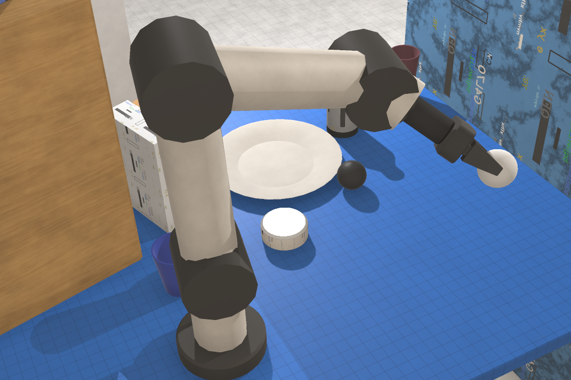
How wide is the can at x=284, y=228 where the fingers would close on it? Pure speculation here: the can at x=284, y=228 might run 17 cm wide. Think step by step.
Distance ~ 141.5 cm
Edge pixels: (261, 229), (307, 229)
Size in pixels = 307 - 261 = 46 px
Focal length ~ 800 px
True size = distance * size in pixels / focal length = 141.5 * 46 / 800 = 8.1 cm
